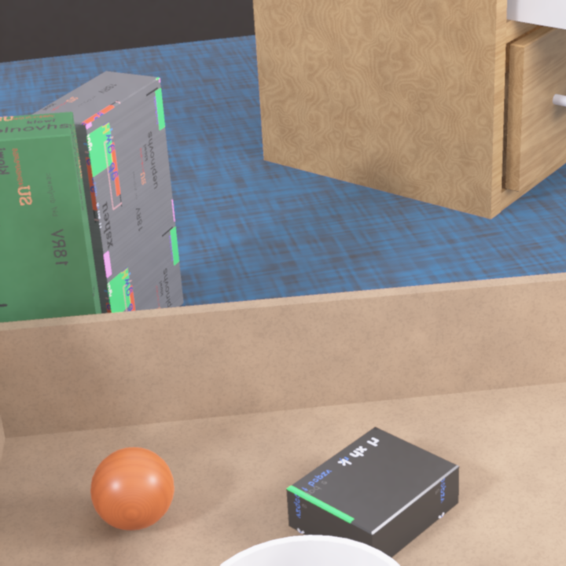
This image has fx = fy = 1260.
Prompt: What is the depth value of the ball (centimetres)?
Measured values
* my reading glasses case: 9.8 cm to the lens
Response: The camera is separated from the ball by 63.8 cm.

